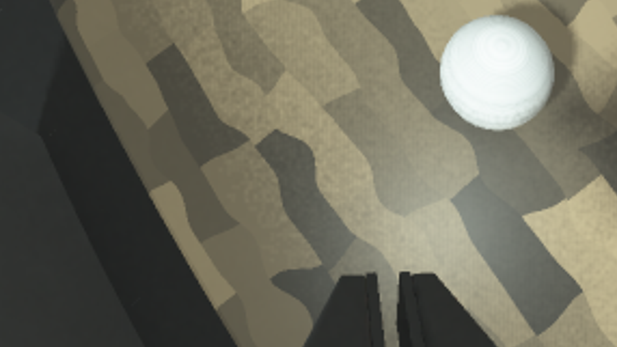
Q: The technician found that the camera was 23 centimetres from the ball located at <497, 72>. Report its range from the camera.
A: 23 centimetres.
